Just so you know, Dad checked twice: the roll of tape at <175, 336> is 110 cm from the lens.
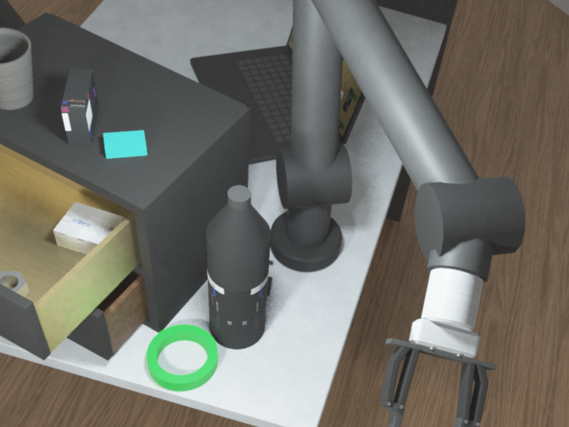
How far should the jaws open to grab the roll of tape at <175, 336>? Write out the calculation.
Depth: about 110.0 cm (from the question)
Opposite edges: (146, 357), (217, 357)
Apparent span = 217 - 146 = 71 px
Focal length: about 750 px
True span = depth * apparent span / focal length = 110.0 * 71 / 750 = 10.4 cm
